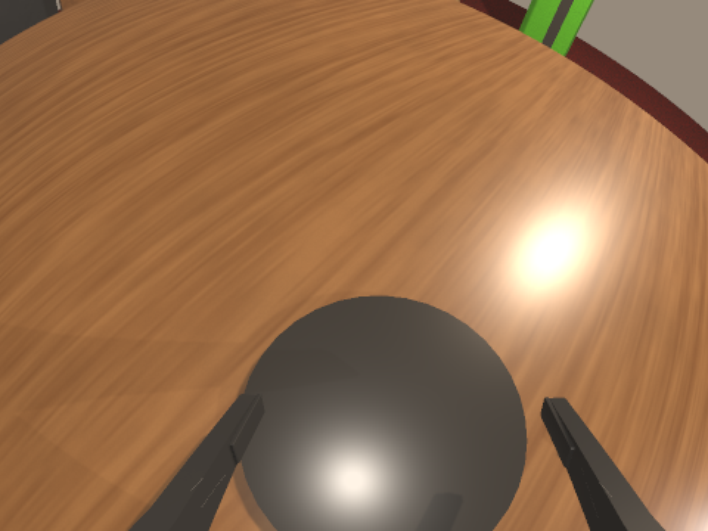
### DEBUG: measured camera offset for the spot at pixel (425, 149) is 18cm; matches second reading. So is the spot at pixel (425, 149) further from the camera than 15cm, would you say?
Yes.

